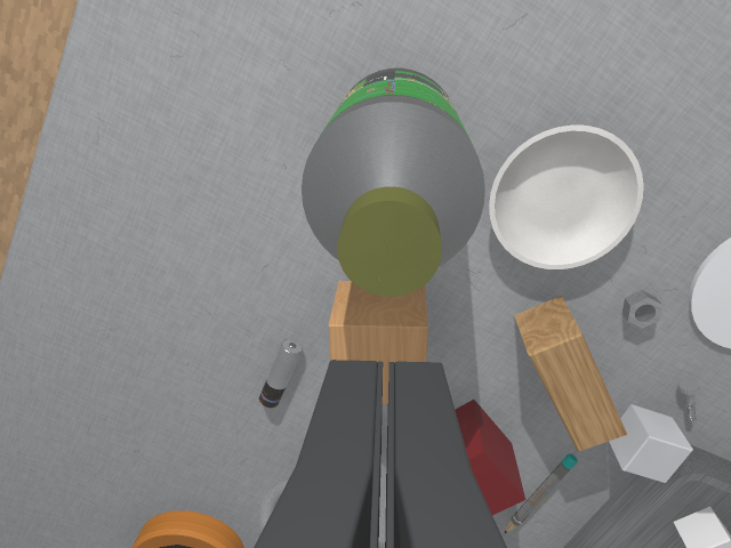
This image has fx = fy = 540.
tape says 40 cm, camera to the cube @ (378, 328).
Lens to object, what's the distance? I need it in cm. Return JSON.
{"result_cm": 40}
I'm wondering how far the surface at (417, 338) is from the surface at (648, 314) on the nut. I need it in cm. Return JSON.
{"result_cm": 21}
